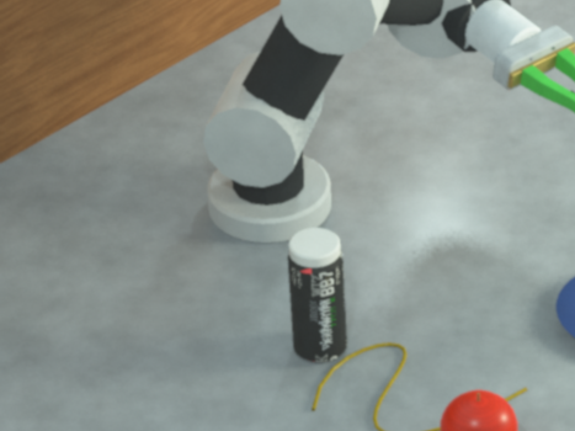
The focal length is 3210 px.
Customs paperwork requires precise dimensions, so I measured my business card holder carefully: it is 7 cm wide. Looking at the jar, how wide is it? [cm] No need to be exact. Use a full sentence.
For the jar, the width is 6 cm.
